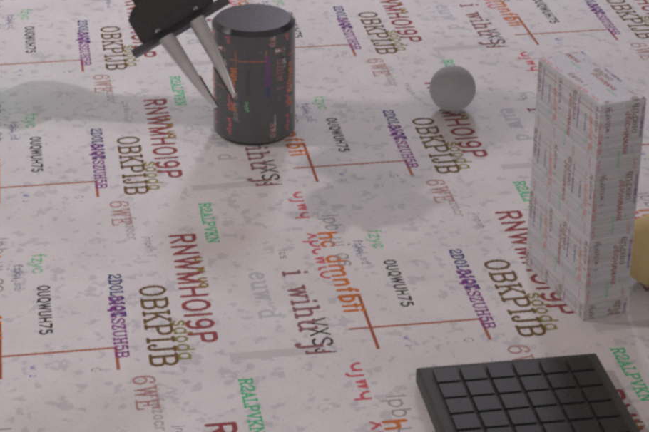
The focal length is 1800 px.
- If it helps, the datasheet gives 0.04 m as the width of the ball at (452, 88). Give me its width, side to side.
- 0.04 m
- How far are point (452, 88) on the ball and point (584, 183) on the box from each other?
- It comes to 0.35 m.
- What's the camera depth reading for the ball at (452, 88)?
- 1.57 m from the camera.
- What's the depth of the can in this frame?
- It's 1.5 m away.
